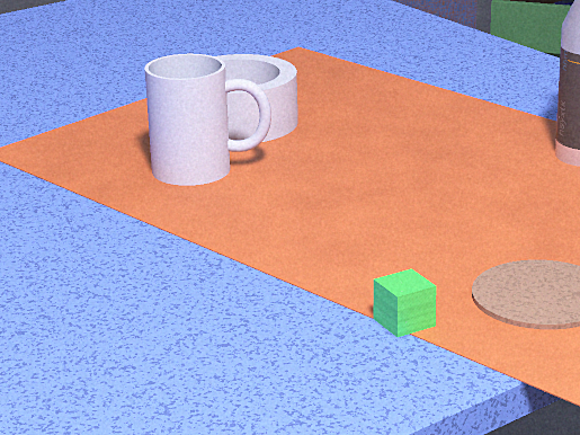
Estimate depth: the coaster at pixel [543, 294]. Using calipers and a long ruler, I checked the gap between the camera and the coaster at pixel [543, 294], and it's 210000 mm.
About 1080 mm, going by the photo. Is 210000 mm a typo?

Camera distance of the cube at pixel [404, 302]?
Around 1030 mm

